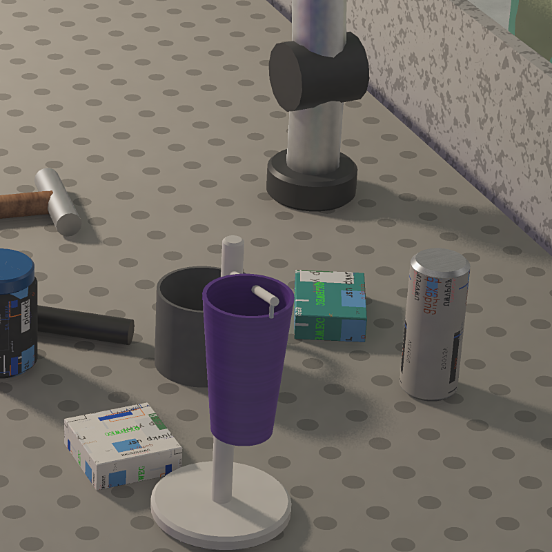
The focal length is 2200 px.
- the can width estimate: 0.05 m
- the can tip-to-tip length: 0.14 m
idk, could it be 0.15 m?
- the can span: 0.14 m
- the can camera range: 1.96 m
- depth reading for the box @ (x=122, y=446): 1.88 m
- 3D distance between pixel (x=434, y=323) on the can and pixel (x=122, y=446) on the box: 0.31 m
